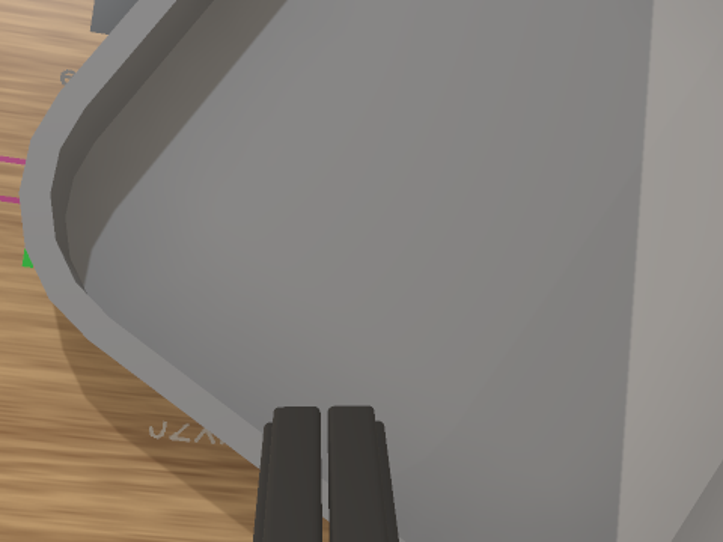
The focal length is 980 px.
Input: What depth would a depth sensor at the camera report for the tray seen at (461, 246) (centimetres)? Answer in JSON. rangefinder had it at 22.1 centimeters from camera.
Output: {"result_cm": 22.1}
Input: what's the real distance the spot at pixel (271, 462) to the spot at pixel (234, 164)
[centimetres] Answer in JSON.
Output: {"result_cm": 13.6}
